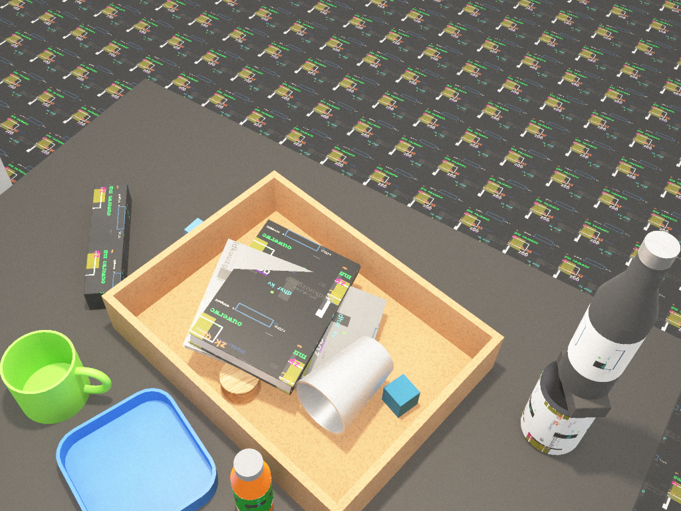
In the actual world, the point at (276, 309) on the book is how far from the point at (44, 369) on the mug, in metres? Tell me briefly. Approximately 0.305 m.
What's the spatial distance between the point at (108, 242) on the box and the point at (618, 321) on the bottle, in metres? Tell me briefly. Roughly 0.673 m.
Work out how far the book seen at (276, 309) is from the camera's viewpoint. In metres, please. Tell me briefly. Approximately 0.952 m.
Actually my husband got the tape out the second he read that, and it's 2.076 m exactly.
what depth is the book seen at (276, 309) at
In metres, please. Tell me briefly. You said it's 2.076 m.
